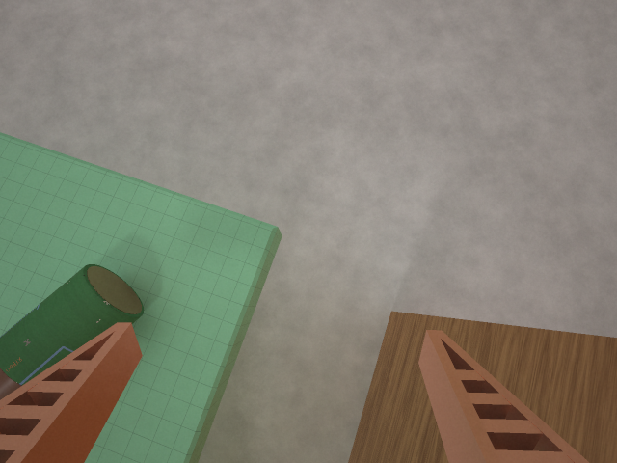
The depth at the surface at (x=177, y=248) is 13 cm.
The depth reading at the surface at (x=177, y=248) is 13 cm.
